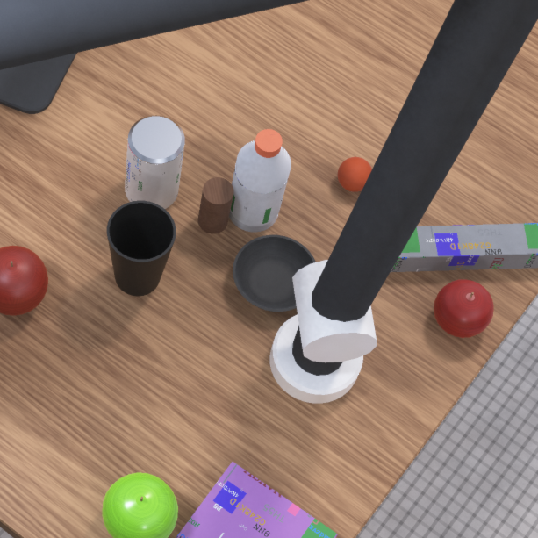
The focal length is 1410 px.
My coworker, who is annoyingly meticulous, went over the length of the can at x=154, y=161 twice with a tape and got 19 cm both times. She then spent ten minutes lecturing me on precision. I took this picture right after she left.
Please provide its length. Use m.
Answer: 0.19 metres
